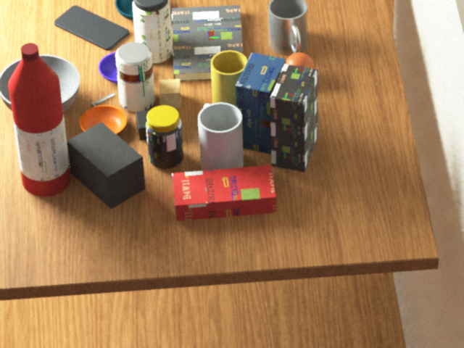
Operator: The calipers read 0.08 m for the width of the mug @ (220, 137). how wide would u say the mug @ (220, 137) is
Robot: 0.08 m
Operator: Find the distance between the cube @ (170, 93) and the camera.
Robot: 3.85 m
